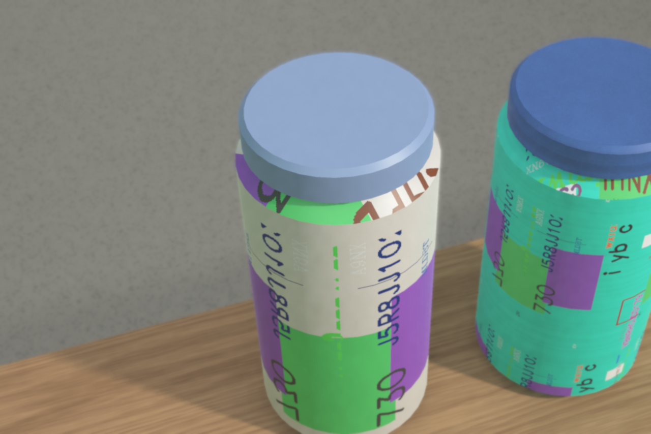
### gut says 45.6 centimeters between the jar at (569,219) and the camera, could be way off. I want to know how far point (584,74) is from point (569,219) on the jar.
5.3 centimeters

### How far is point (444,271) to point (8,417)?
21.1 centimeters

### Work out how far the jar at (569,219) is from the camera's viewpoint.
35.1 centimeters

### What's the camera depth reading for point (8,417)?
43.1 centimeters

